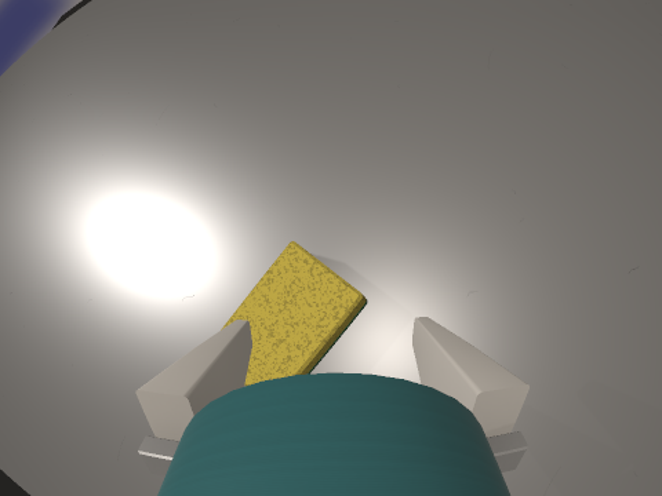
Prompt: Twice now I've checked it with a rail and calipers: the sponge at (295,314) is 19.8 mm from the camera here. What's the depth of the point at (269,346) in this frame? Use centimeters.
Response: ~19.6 cm

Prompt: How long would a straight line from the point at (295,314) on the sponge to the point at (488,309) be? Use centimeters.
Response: ~11.9 cm

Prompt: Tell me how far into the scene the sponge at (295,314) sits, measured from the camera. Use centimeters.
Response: It looks closer to 19.8 cm, so I'd double-check that 19.8 mm.

